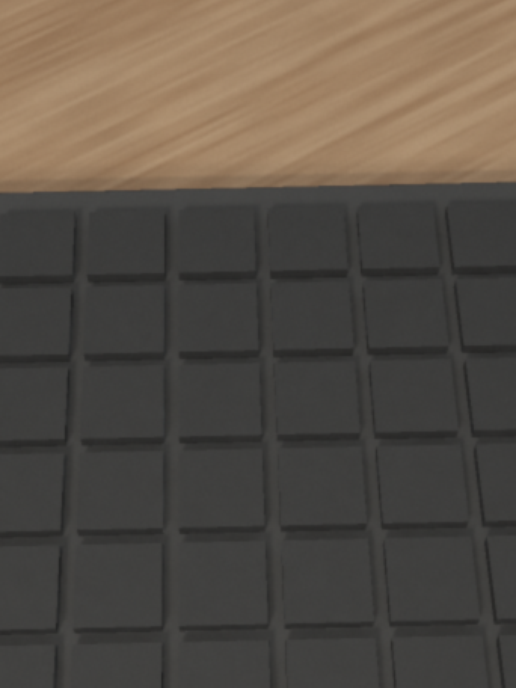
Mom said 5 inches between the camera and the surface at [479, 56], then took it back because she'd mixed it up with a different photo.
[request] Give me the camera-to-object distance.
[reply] around 12 inches
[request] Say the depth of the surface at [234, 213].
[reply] around 11 inches
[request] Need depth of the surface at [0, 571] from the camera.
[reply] around 9 inches
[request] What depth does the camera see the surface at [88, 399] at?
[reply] around 10 inches
